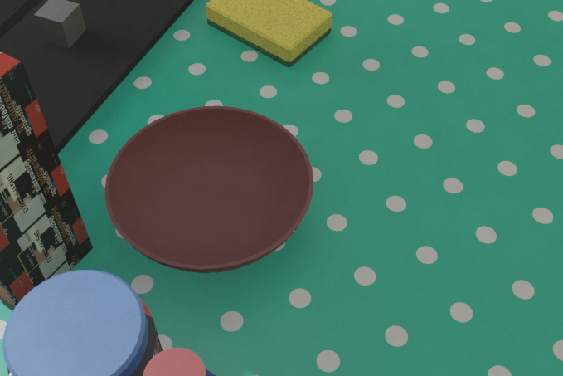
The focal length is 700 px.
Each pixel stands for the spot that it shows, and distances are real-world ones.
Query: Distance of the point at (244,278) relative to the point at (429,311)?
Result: About 140 mm apart.
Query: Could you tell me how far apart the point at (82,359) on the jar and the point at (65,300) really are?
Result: They're about 38 mm apart.
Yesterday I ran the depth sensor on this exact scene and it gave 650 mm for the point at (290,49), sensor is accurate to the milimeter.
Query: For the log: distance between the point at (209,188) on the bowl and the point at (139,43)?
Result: 190 mm
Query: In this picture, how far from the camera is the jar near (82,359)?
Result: The depth is 358 mm.
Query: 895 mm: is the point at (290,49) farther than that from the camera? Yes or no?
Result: No
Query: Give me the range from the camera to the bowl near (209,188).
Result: 573 mm.
